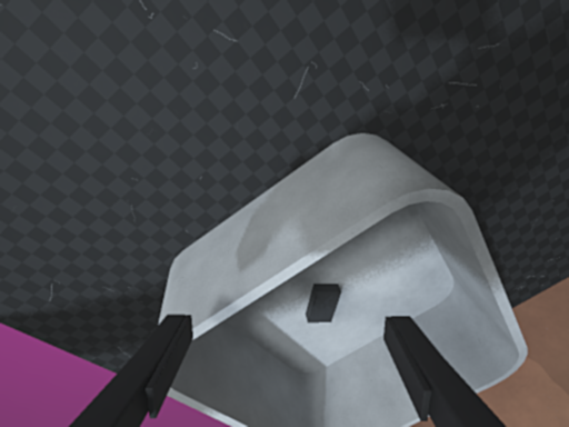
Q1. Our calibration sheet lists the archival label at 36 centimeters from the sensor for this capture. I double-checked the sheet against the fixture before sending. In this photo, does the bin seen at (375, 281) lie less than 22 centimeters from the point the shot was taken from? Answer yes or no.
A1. no

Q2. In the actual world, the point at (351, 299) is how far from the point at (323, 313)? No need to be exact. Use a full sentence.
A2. In the real scene, the point at (351, 299) and the point at (323, 313) are separated by 3 centimeters, point to point.

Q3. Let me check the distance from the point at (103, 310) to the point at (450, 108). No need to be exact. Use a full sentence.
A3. Measured point to point, the point at (103, 310) and the point at (450, 108) are 29 centimeters apart.

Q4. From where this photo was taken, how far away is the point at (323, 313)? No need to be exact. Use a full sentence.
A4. The z-distance from the camera to the point at (323, 313) is 26 centimeters.

